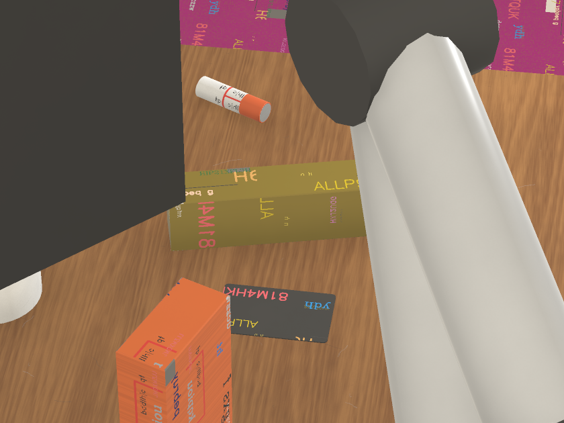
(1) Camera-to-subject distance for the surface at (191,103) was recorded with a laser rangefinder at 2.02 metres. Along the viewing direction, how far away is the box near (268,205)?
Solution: roughly 1.86 metres
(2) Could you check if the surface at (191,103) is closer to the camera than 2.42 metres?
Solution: yes
